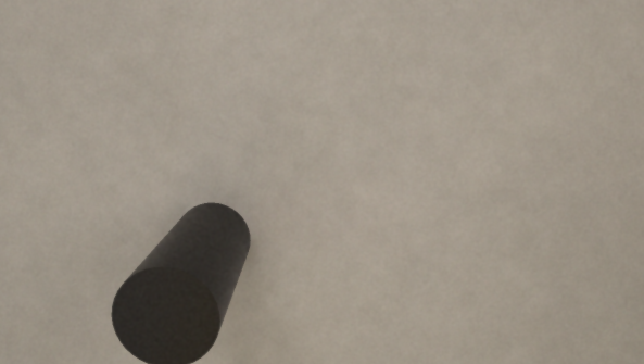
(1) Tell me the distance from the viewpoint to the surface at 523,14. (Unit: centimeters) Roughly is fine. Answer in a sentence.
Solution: The camera depth at the surface at 523,14 is 20 centimetres.
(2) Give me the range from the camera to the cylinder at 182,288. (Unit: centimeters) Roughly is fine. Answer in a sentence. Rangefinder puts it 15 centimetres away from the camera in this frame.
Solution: The z-distance from the camera to the cylinder at 182,288 is 15 centimetres.
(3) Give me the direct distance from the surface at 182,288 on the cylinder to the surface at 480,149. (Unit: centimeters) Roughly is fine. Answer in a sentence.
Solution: Between the surface at 182,288 on the cylinder and the surface at 480,149, the distance is 13 centimetres.
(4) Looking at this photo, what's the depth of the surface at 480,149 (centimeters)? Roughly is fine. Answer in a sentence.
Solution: The distance between the lens and the surface at 480,149 is 22 centimetres.
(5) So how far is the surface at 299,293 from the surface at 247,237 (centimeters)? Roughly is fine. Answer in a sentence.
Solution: The vector from the surface at 299,293 to the surface at 247,237 has a length of 4 centimetres.
